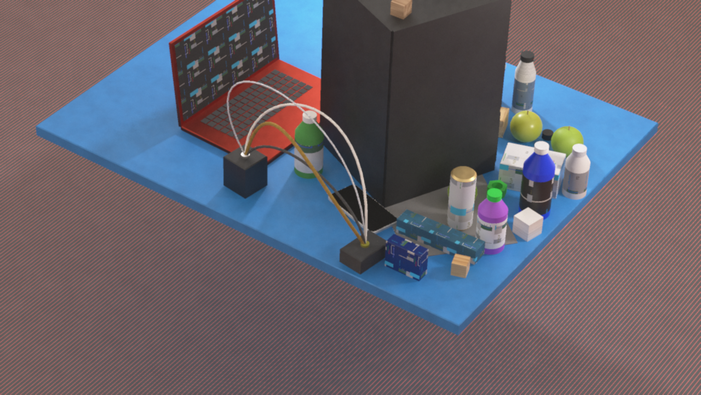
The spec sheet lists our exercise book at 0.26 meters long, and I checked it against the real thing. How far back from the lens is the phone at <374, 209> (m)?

4.04 m.

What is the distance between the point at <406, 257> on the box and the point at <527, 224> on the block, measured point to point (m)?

0.28 m.

